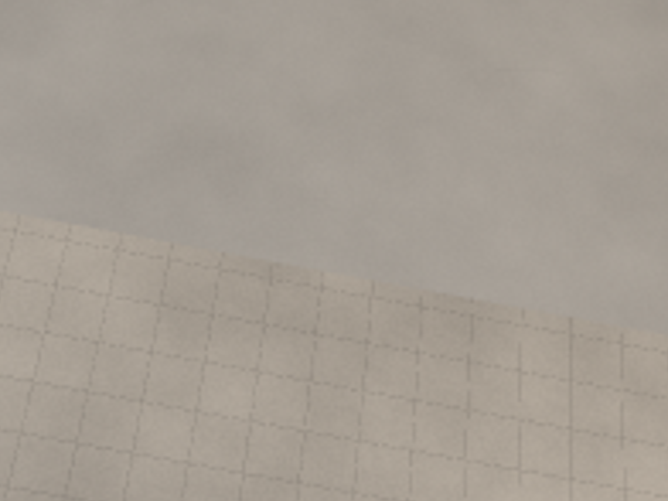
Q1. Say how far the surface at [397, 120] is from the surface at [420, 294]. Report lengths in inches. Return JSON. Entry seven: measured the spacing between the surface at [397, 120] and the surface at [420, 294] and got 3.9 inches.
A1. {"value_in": 3.9}

